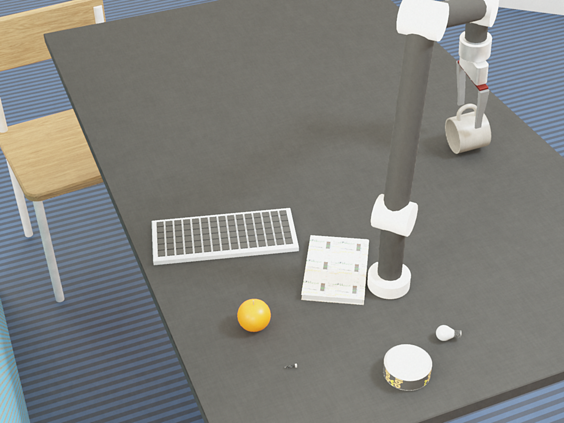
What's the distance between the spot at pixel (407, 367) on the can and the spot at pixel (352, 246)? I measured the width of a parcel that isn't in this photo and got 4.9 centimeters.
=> roughly 36 centimeters
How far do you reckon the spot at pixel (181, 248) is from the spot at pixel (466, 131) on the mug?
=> roughly 72 centimeters
